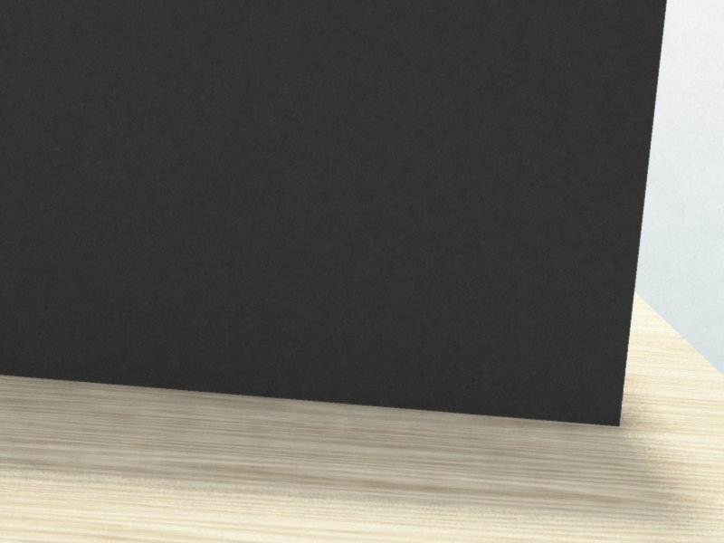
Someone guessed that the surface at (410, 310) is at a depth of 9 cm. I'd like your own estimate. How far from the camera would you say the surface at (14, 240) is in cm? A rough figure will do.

The camera is 67 cm from the surface at (14, 240).

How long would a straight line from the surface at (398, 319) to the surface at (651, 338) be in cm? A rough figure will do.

They're about 24 cm apart.

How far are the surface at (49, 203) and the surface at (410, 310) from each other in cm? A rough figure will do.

About 14 cm apart.

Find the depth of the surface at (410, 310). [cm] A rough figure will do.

I'd say 68 cm.

